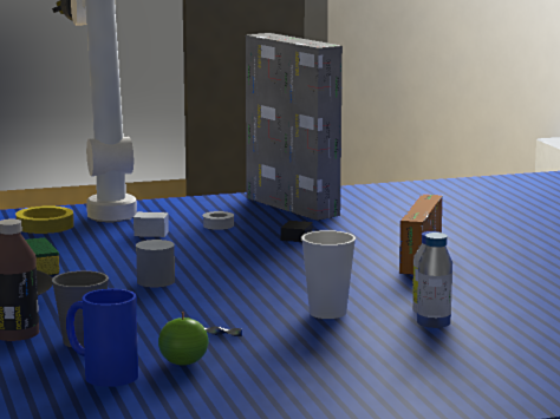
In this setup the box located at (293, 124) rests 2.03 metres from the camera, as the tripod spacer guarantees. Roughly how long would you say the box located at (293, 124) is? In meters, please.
0.25 metres
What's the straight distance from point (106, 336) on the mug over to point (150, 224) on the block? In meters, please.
0.56 metres
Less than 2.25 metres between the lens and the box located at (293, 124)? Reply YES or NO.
YES
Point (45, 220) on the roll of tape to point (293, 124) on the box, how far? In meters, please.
0.37 metres
